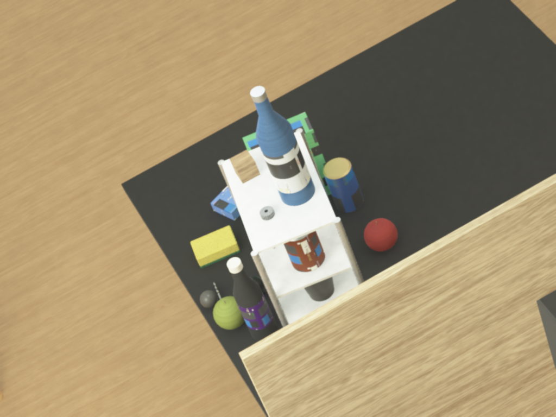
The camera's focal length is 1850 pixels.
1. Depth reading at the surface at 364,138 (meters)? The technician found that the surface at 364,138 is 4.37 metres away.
4.37 metres
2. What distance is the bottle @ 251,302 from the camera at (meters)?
3.94 metres
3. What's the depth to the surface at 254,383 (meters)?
3.56 metres
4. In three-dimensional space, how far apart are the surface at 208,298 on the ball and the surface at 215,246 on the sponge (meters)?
0.16 metres
